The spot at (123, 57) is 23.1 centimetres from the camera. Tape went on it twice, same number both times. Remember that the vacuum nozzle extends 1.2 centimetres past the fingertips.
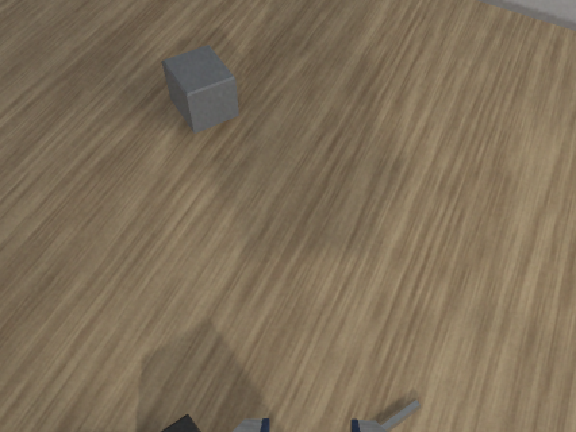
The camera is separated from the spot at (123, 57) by 23.1 centimetres.
